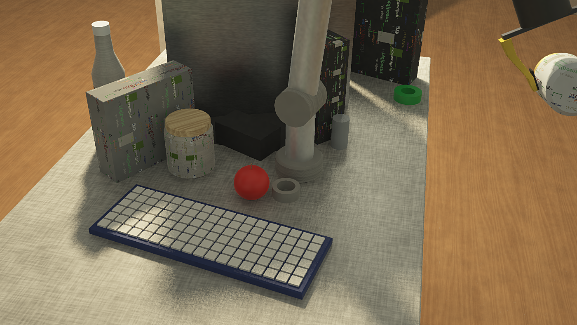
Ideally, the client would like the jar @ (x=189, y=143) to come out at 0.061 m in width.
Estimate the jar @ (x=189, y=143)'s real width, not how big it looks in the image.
About 0.084 m.
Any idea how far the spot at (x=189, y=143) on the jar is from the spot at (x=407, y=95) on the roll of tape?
About 0.532 m.
